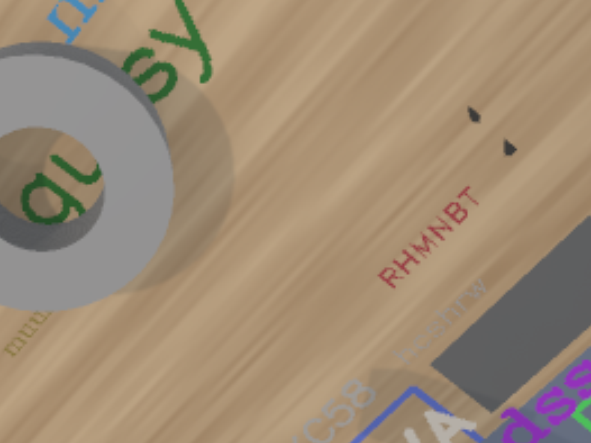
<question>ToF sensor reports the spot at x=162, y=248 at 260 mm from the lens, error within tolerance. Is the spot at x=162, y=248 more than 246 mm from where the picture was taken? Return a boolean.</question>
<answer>True</answer>
